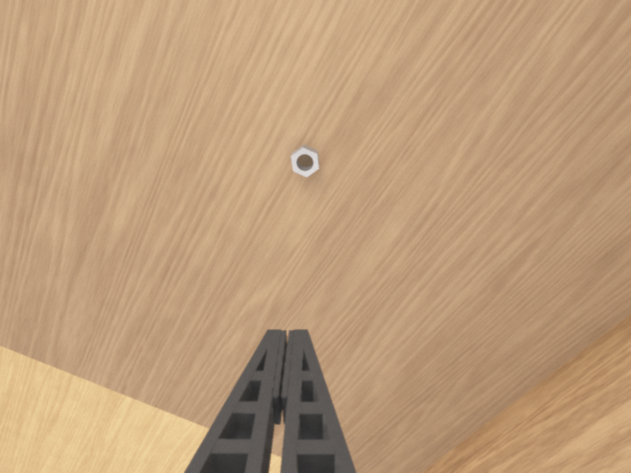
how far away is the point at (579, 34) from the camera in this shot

Approximately 0.306 meters

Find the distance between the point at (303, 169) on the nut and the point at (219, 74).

Approximately 0.116 meters

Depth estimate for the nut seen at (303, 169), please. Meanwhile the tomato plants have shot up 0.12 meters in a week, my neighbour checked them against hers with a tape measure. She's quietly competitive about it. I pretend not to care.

Approximately 0.363 meters

